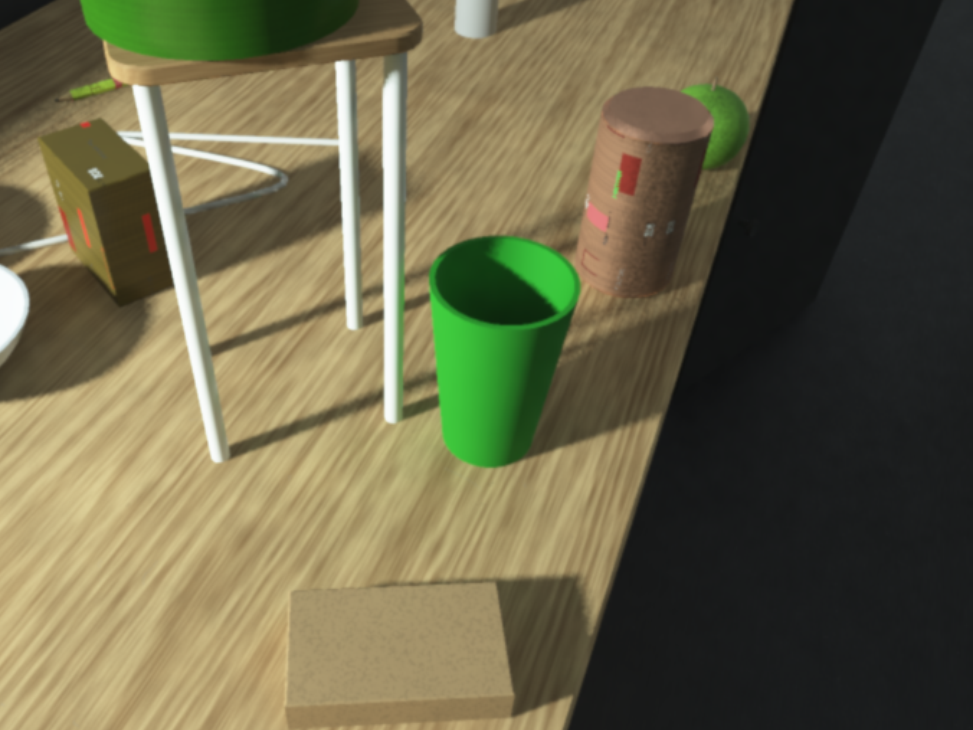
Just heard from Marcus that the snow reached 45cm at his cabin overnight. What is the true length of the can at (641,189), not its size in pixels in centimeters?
13.3cm.
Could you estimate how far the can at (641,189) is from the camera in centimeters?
53.2cm.
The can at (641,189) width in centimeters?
6.4cm.
